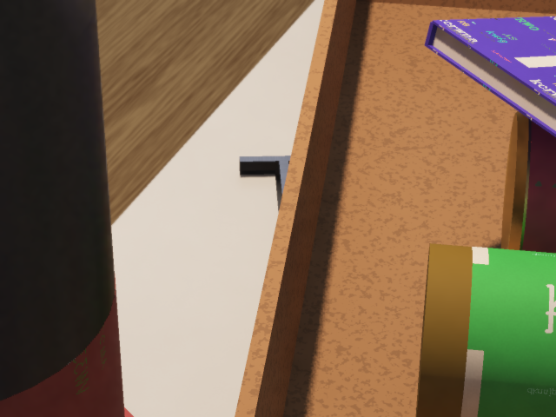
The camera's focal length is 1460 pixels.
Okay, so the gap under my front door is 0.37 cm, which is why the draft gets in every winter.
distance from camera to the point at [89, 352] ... 34 cm.
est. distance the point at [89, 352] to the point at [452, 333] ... 18 cm.
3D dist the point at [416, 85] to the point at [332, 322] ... 19 cm.
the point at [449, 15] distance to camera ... 80 cm.
